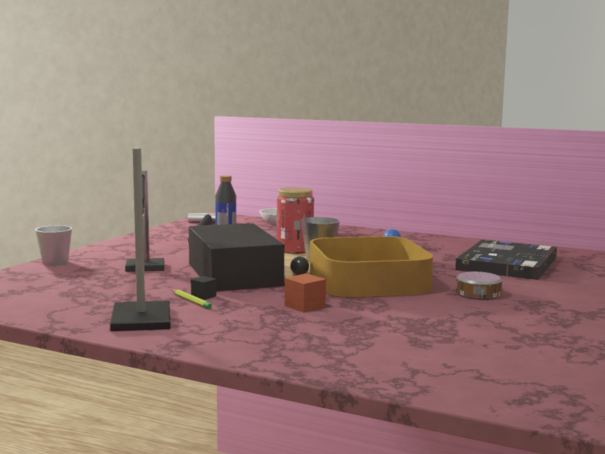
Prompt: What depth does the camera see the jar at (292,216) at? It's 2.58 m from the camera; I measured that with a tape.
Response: Depth: 2.58 m.

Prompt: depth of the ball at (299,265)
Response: 2.31 m.

